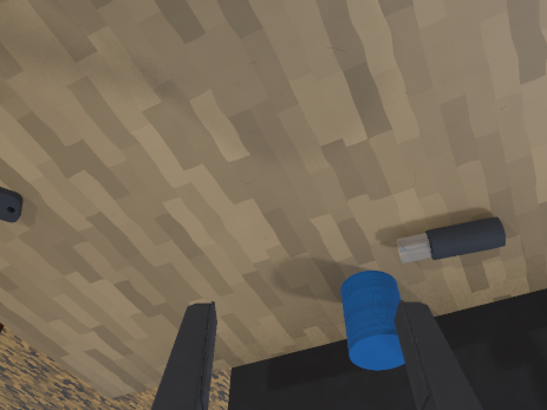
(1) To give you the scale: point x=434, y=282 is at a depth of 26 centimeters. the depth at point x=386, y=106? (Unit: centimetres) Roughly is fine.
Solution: Roughly 19 centimeters.
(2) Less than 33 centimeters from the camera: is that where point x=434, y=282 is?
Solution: Yes.
